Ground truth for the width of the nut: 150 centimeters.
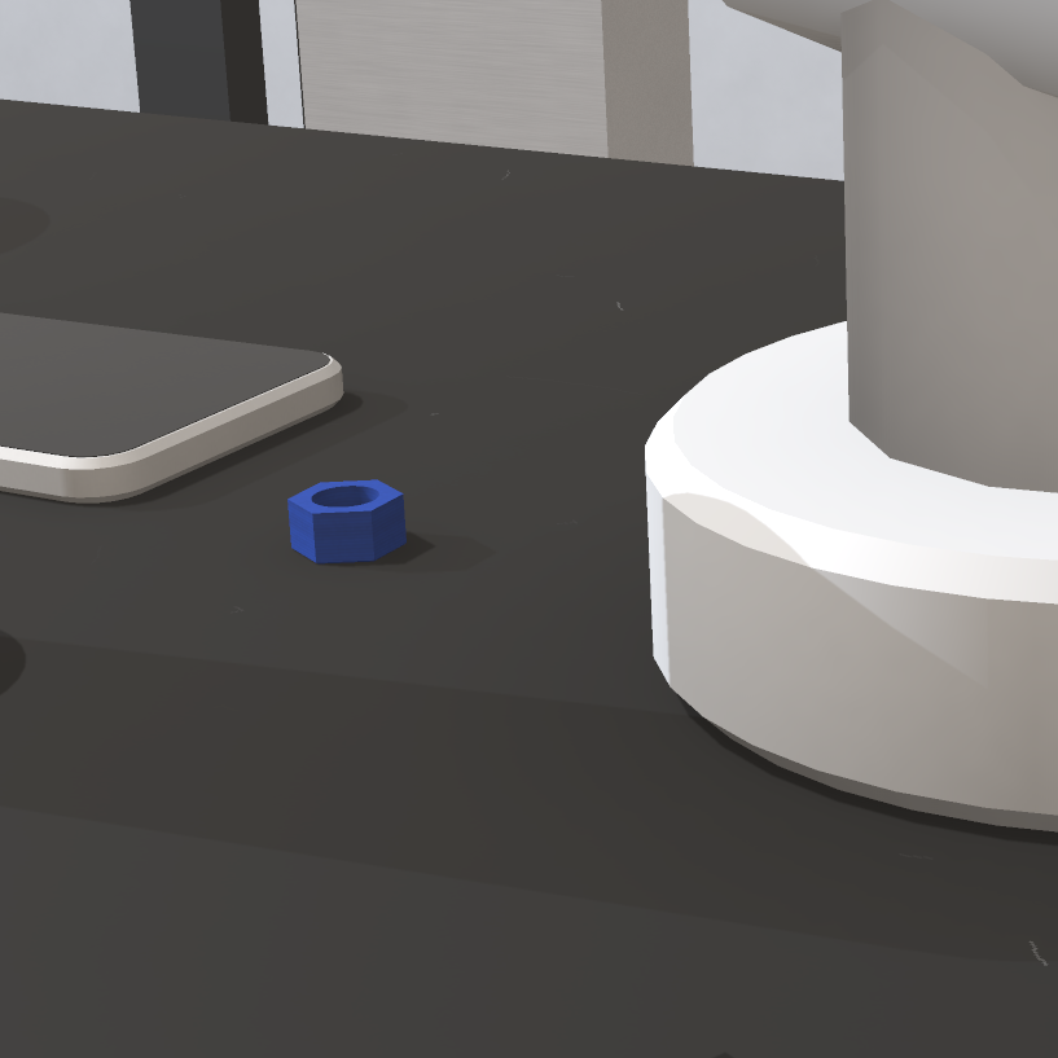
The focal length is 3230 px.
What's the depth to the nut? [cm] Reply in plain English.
Looks like 50.7 centimeters.
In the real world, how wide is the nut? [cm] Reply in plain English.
About 1.8 centimeters, going by the photo. Is 150 centimeters a typo?
